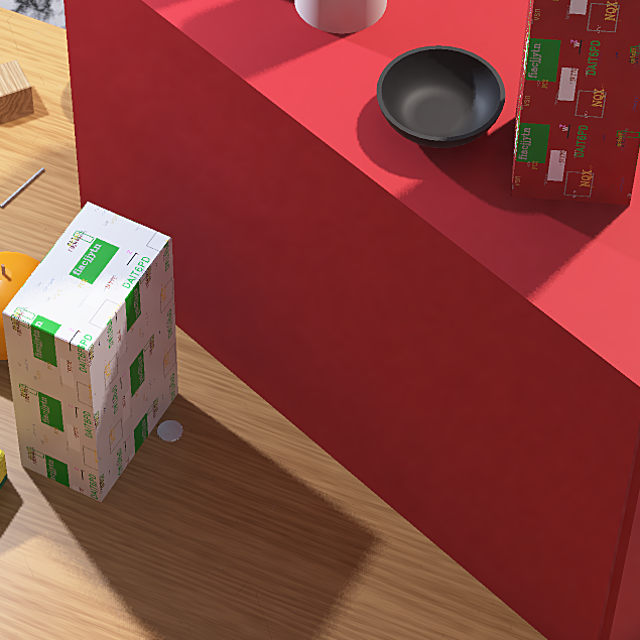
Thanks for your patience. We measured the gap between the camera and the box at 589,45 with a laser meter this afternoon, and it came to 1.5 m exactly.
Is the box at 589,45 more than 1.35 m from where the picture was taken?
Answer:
Yep.
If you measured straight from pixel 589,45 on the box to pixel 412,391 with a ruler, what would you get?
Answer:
0.32 m.
